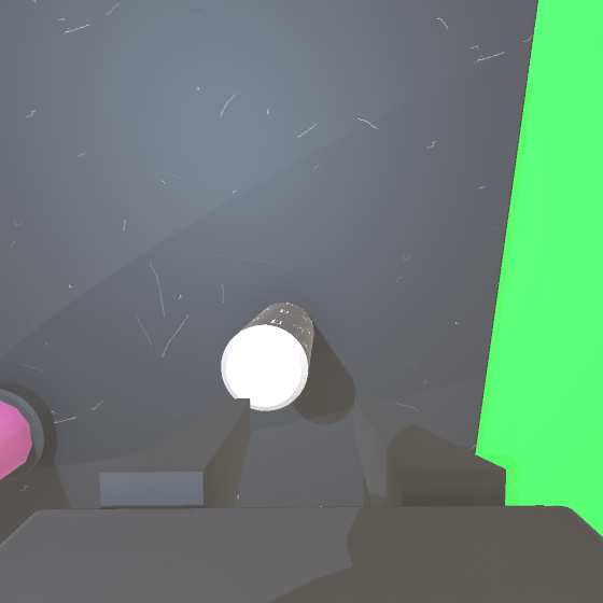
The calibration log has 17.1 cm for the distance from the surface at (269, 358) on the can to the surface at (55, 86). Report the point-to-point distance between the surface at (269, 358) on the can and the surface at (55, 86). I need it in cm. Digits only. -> 17.1
